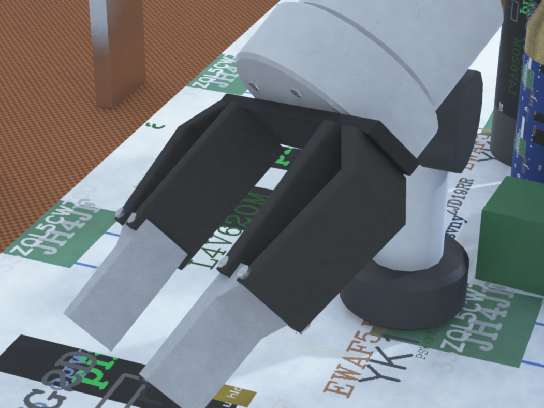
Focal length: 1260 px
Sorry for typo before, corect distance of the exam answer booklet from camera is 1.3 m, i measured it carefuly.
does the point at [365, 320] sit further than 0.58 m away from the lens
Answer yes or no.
Yes

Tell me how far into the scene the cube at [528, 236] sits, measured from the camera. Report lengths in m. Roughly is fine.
0.79

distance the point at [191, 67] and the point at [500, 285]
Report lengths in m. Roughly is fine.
2.71

